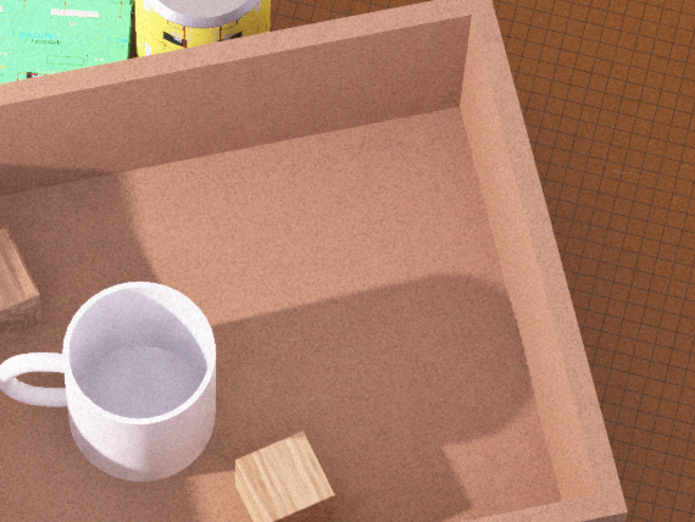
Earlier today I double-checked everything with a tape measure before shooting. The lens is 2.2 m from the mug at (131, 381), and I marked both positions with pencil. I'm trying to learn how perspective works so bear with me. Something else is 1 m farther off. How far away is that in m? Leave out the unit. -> 3.2
